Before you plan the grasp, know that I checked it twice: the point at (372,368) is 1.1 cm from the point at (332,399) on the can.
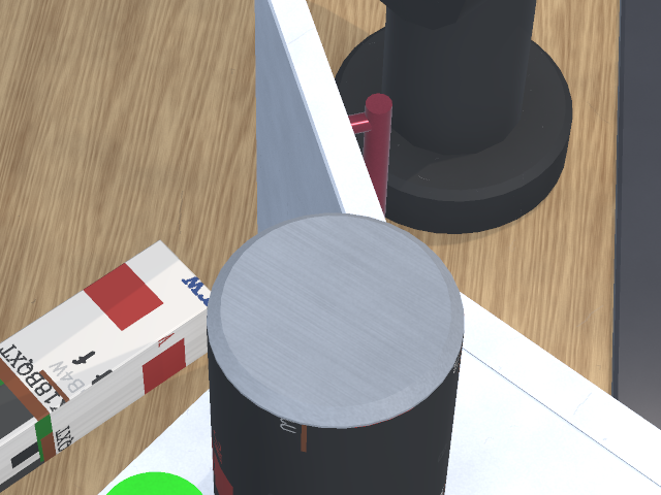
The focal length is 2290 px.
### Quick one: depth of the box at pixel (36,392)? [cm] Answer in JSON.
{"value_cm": 74.2}

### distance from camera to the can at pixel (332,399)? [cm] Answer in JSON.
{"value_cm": 45.6}

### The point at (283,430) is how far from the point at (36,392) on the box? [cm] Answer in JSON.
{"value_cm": 29.4}

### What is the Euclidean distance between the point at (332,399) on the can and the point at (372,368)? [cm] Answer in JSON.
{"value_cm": 1.1}

